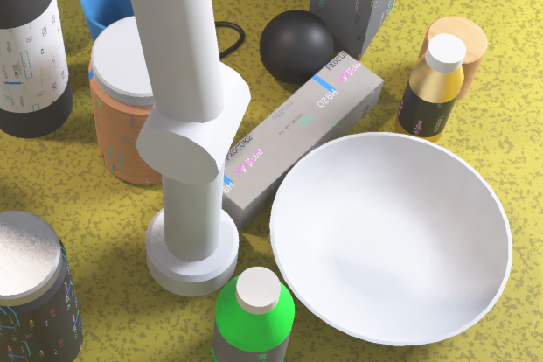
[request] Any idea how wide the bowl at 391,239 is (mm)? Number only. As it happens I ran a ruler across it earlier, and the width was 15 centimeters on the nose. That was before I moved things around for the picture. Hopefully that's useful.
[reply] 150
